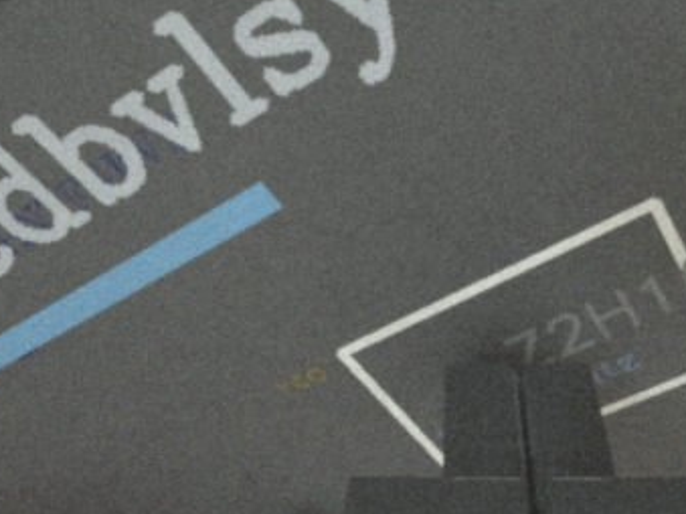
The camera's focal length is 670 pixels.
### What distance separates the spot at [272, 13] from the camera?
It's roughly 82 mm from the lens.

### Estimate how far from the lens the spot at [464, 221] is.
About 95 mm from the camera.

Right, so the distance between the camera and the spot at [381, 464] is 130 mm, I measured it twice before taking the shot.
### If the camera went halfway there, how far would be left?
That would be 65 mm.

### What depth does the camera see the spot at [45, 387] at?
The camera is 127 mm from the spot at [45, 387].

